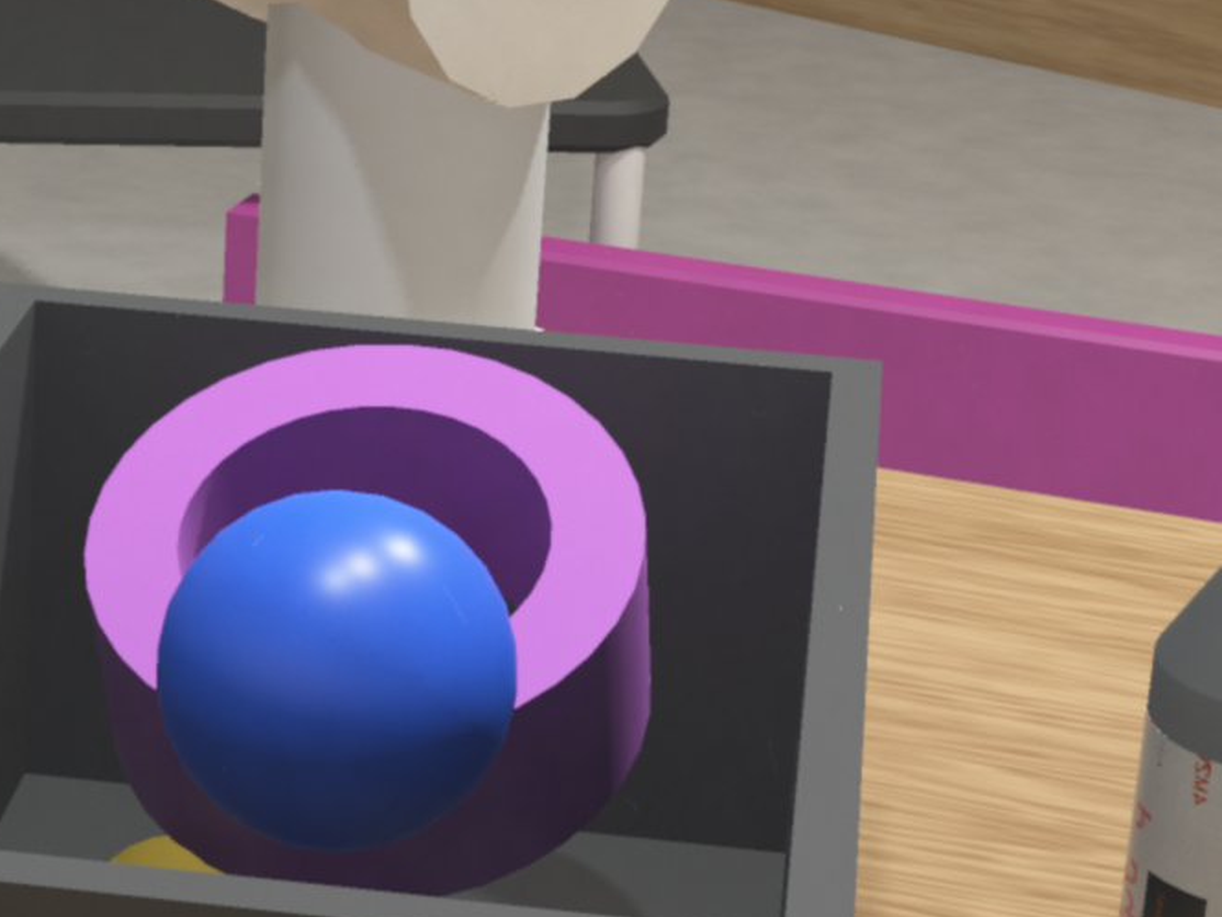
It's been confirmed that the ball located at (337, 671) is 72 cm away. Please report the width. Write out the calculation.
Depth = 72.0 cm, as given
Opposite edges: (157, 671), (515, 671)
Size in pixels = 515 - 157 = 358 px
Focal length ≈ 3970 px
Real size = depth × size in pixels / focal length = 72.0 × 358 / 3970 = 6.5 cm
